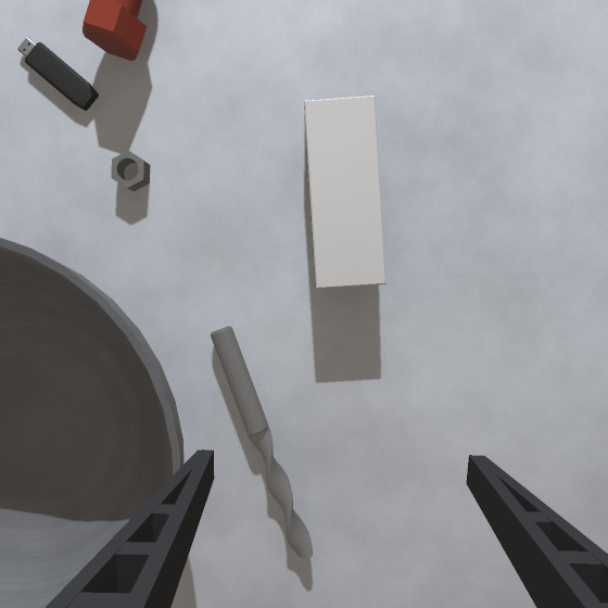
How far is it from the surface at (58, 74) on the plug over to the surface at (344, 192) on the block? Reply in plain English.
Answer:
Approximately 6.1 inches.
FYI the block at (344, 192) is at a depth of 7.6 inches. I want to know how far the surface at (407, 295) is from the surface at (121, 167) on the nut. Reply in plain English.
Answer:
It comes to 5.9 inches.
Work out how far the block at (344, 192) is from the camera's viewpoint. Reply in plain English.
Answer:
According to the information above, 7.6 inches.
